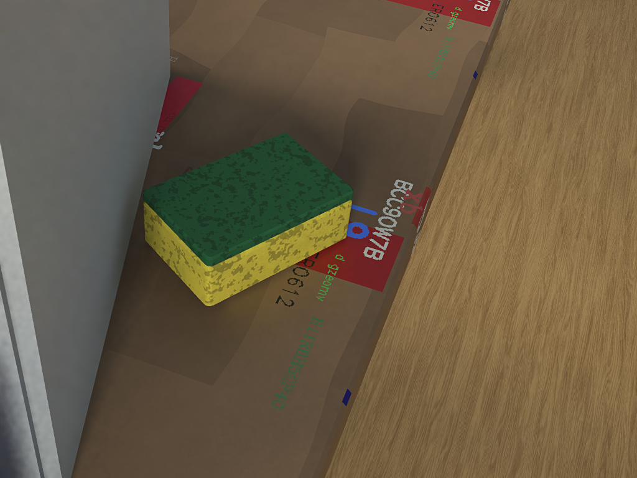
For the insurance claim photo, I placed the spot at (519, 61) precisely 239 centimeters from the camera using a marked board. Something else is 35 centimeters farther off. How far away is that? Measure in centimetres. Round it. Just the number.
274
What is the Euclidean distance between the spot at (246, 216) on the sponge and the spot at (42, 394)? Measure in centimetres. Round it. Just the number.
15
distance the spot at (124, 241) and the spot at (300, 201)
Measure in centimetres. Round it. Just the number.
9
